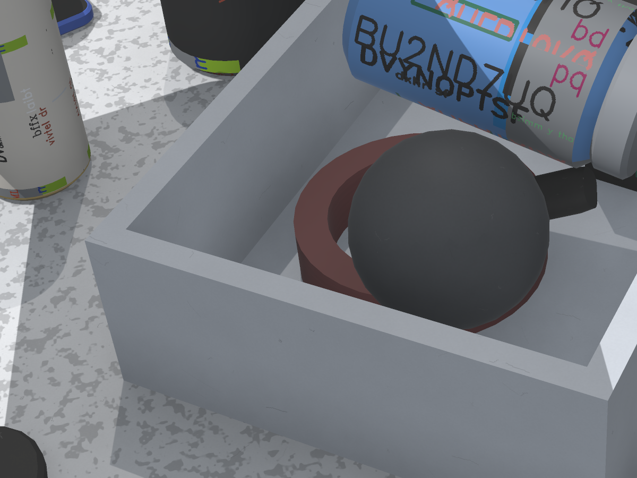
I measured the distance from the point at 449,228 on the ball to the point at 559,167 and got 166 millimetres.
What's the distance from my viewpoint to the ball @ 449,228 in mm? approximately 508 millimetres
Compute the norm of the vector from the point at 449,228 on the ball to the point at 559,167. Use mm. 166 millimetres
